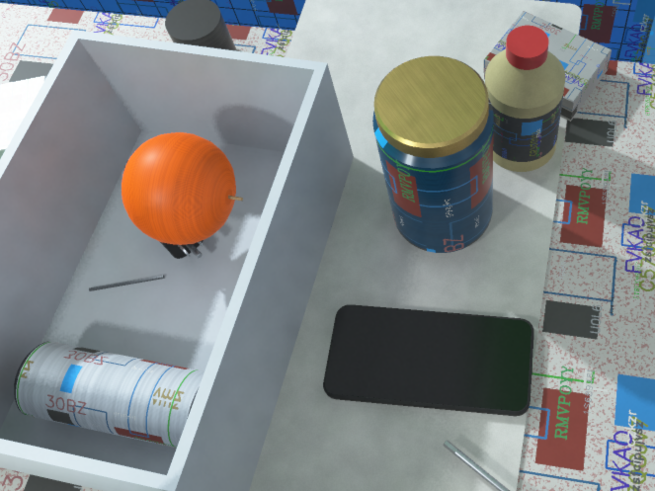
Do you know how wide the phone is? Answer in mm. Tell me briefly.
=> Around 71 mm, I'd say.
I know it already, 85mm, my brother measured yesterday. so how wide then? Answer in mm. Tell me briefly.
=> I'll go with the given 85 mm.
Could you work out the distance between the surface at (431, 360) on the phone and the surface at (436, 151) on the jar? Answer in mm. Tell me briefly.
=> I get 193 mm.
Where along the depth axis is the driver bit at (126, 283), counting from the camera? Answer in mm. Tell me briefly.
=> 712 mm.
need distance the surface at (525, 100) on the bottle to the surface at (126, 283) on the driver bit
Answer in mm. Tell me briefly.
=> I get 406 mm.
